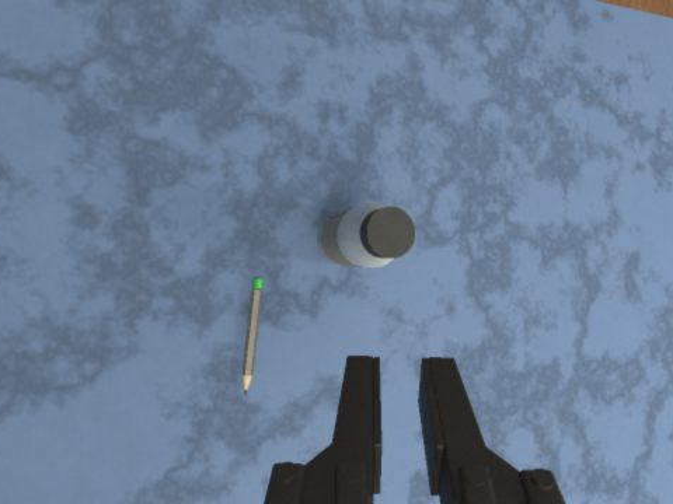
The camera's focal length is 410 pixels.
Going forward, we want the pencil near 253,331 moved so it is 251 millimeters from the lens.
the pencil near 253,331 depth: 309 millimeters
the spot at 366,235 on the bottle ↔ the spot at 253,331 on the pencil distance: 128 millimeters
